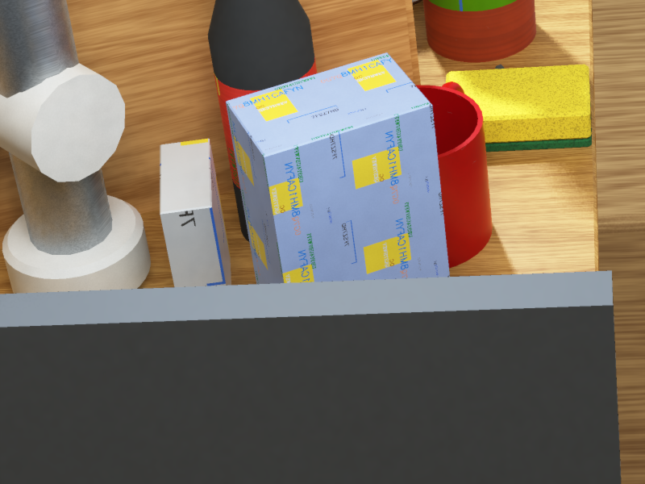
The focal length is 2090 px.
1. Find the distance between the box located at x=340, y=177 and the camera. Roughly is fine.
107 cm
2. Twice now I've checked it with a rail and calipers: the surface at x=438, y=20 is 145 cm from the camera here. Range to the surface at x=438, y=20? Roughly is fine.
145 cm
